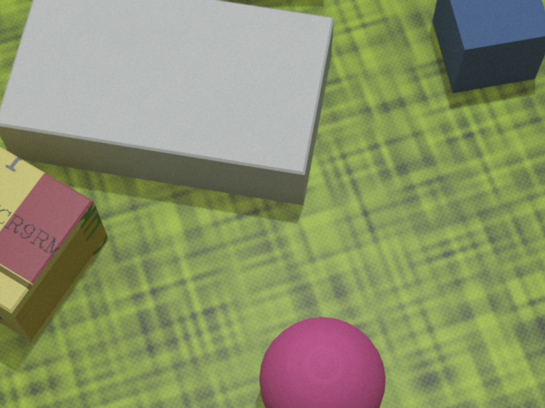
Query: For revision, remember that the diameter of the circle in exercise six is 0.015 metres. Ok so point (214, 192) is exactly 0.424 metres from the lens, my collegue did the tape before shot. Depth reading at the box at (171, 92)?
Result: 0.408 metres
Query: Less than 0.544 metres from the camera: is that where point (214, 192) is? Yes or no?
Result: yes
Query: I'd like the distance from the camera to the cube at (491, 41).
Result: 0.41 metres
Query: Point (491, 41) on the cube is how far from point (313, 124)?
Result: 0.071 metres
